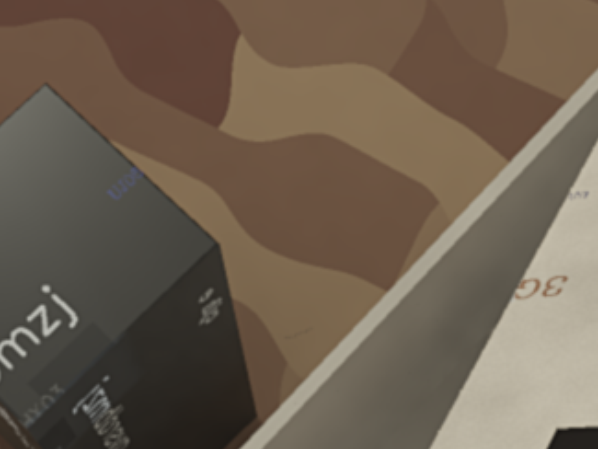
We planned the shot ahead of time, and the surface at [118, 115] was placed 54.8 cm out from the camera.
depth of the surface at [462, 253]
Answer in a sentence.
That's 40.7 cm.
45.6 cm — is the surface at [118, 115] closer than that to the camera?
No.
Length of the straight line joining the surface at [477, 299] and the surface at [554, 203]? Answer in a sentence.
It comes to 3.2 cm.
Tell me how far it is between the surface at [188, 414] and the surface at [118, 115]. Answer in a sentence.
I get 12.9 cm.
